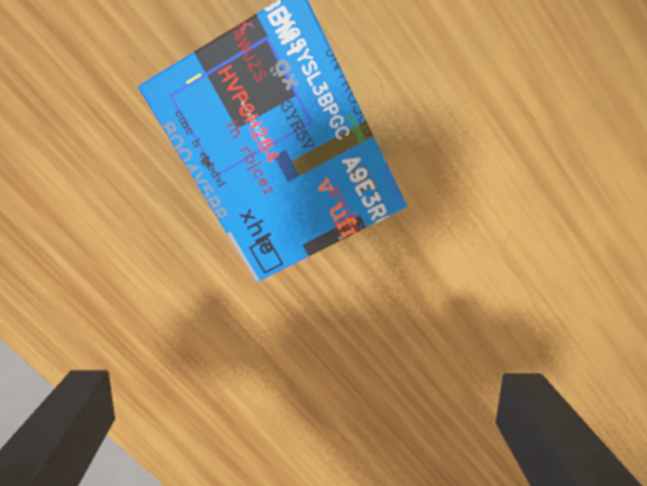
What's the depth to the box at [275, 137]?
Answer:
16.1 cm.
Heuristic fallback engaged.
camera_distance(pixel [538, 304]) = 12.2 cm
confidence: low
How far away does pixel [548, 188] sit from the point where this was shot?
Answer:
21.6 cm.
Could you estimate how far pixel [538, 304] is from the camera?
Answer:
23.2 cm.
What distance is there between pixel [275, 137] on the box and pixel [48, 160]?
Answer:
10.8 cm.
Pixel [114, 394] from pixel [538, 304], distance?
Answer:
20.2 cm.
